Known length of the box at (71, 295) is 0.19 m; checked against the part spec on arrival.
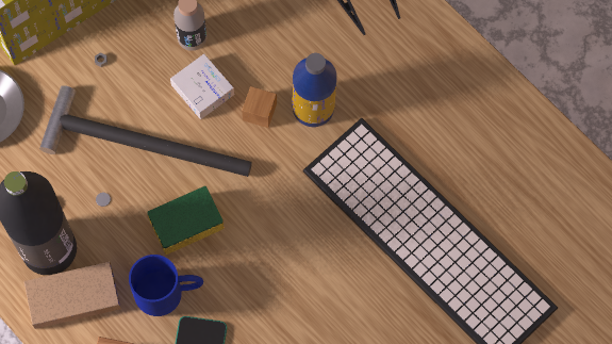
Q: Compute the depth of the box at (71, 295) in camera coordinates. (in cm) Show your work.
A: Actual size ≈ 19.0 cm (as stated)
Edges: (29, 305), (115, 285)
Apparent size = √((115 − 29)² + (305 − 285)²) = 88 px
Focal length ≈ 1490 px
Distance = focal length × actual size / apparent size = 1490 × 19.0 / 88 = 321.7 cm
